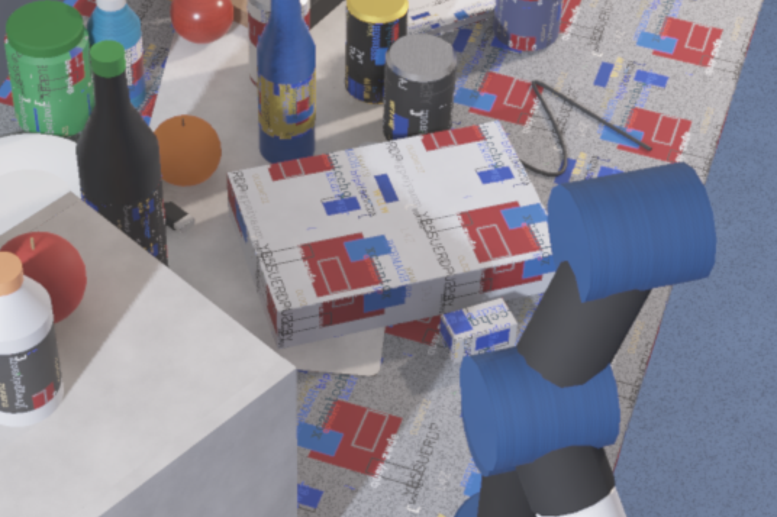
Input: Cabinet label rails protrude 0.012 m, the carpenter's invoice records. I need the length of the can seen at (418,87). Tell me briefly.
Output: 0.11 m.
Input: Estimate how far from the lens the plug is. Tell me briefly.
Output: About 1.87 m from the camera.
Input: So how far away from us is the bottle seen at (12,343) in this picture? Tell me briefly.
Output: Around 1.28 m.
